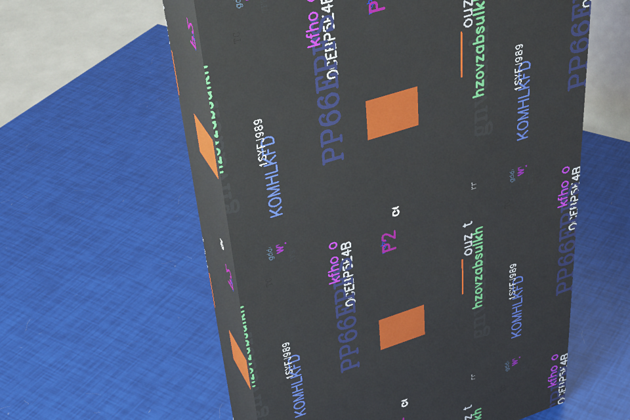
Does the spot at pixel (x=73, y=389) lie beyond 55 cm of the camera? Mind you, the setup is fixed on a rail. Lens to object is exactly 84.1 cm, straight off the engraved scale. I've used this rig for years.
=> Yes.
